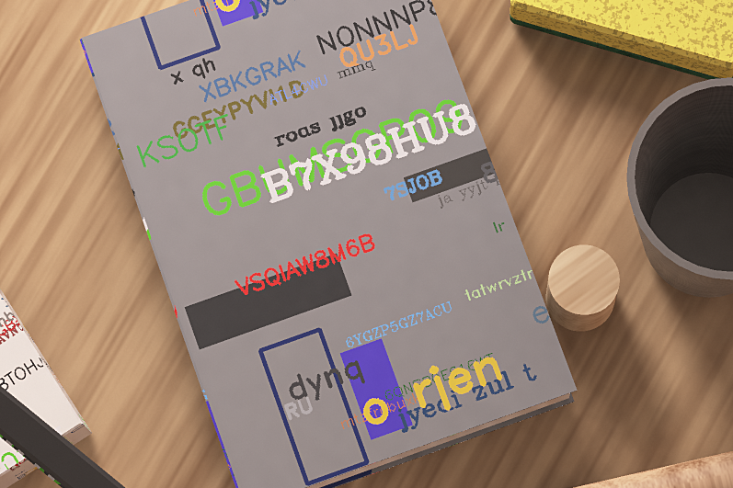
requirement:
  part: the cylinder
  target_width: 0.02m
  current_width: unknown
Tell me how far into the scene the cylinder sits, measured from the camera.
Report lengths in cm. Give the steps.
Physical size ≈ 2.7 cm
Endpoints: (548, 282), (616, 293)
Size in the image = sqrt((616 - 548)^2 + (293 - 282)^2) = 69 px
Focal length ≈ 2820 px
Distance from the camera = focal length * physical size / size in the image = 2820 * 2.7 / 69 = 110.3 cm
